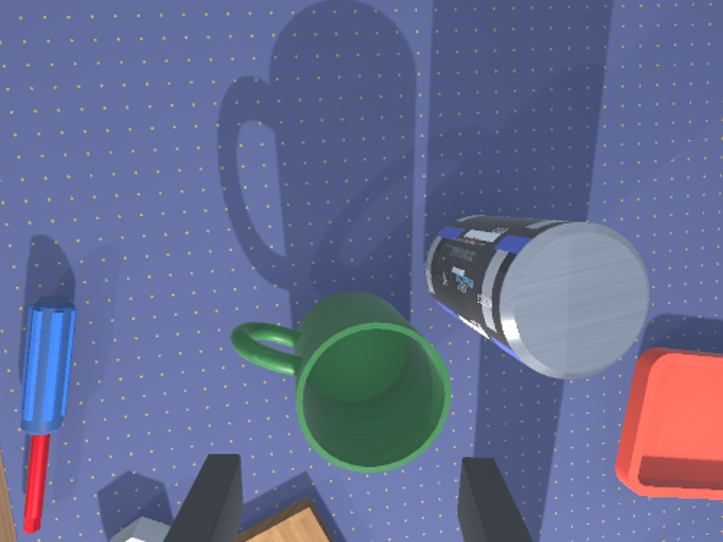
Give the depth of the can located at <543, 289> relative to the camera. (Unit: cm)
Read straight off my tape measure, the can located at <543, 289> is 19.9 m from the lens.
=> That 19.9 m doesn't fit this picture. I'd estimate 19.9cm.
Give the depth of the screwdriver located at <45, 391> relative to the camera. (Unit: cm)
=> around 27.4cm
